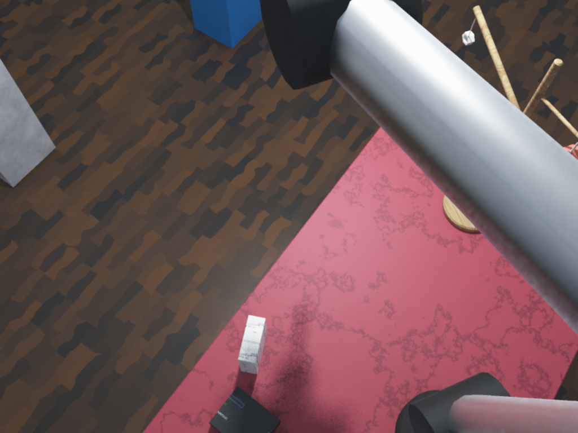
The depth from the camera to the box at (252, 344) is 92 cm.
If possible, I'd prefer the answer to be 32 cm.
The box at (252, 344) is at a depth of 92 cm.
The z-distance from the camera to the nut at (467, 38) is 96 cm.
